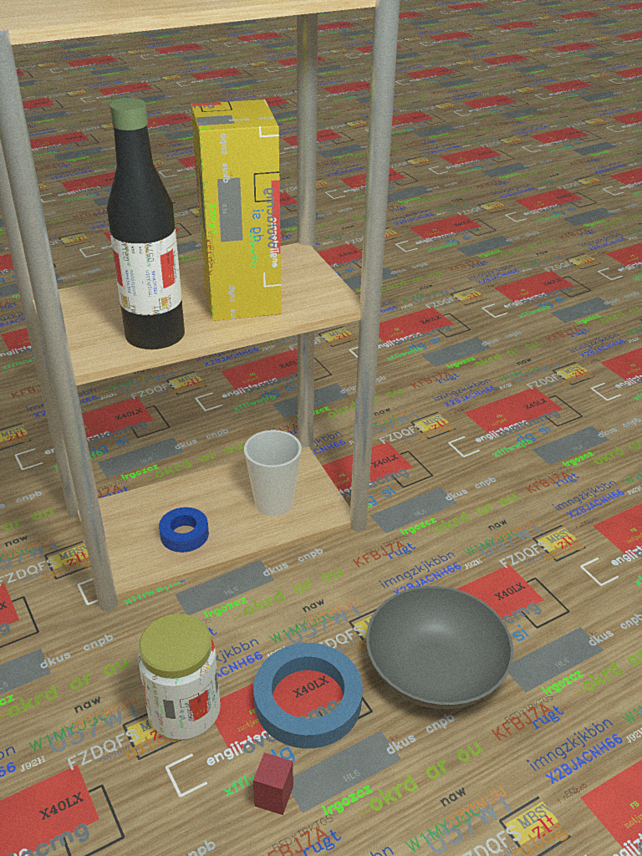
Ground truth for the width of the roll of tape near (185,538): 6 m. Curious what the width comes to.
6 m can't be right. It looks like about 6 centimeters.

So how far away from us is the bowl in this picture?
roughly 100.7 centimeters

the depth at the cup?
roughly 110.6 centimeters

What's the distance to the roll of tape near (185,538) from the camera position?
roughly 109.7 centimeters

